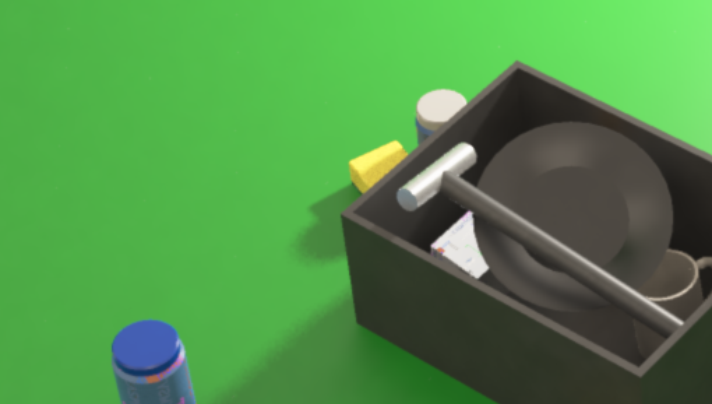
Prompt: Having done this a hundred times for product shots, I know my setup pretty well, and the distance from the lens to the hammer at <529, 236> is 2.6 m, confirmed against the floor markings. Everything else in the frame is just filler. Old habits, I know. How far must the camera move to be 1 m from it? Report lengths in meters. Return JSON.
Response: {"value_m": 1.6}

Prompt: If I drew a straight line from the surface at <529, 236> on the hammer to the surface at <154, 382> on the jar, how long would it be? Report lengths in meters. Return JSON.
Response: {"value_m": 0.4}

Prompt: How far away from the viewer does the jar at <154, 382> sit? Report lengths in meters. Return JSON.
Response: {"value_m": 2.6}

